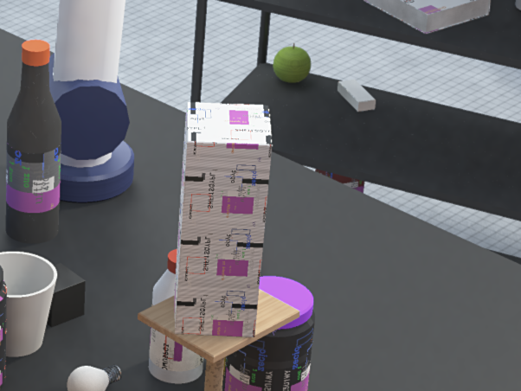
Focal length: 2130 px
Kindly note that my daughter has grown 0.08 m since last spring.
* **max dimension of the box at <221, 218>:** 0.2 m.
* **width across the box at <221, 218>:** 0.07 m.
